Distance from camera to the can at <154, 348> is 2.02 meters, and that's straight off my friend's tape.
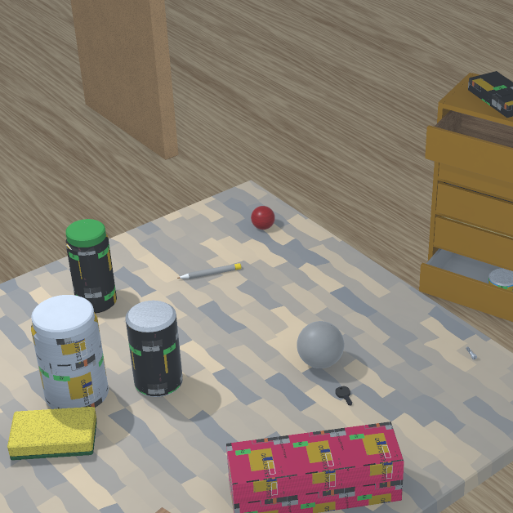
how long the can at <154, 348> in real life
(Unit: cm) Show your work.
Depth ~ 202.0 cm, as given
Opposite edges: (149, 300), (159, 396)
Apparent size = sqrt((159 - 149)**2 + (396 - 300)**2) = 97 px
Focal length ~ 1120 px
Physical size = depth * apparent size / focal length = 202.0 * 97 / 1120 = 17.5 cm
